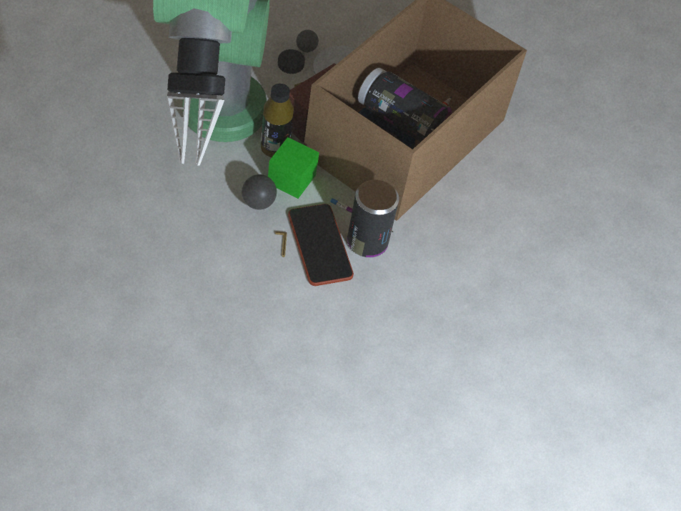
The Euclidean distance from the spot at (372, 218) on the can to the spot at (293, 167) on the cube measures 0.18 m.
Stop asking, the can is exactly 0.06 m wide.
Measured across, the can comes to 0.06 m.
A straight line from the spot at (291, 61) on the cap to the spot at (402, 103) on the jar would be 0.26 m long.
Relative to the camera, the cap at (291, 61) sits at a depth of 1.99 m.
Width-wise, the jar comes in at 0.07 m.
